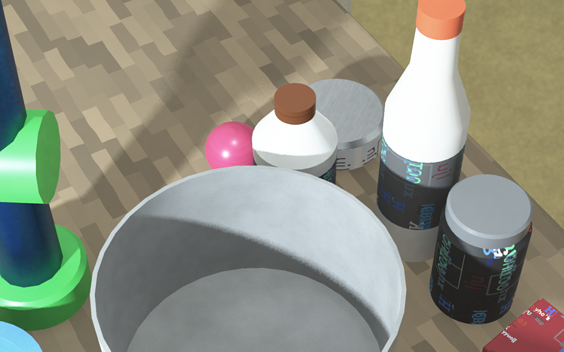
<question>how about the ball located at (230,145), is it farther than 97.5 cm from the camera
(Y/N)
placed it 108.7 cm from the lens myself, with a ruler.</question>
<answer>Y.</answer>
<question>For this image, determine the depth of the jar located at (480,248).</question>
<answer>91.8 cm.</answer>
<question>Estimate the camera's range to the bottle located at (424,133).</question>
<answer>92 cm.</answer>
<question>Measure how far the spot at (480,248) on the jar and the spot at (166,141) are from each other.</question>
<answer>40.6 cm.</answer>
